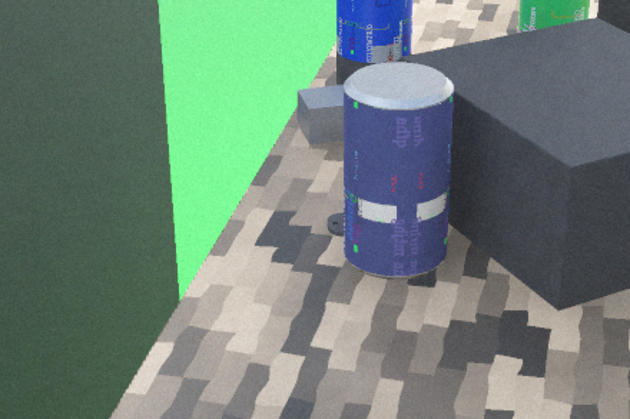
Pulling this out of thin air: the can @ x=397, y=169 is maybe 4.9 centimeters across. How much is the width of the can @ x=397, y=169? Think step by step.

Distance ≈ 79.7 cm
Endpoints: (344, 170), (450, 170)
Size in the image = 450 - 344 = 106 px
Focal length ≈ 1320 px
Real size = distance · size in the image / focal length = 79.7 · 106 / 1320 = 6.4 cm
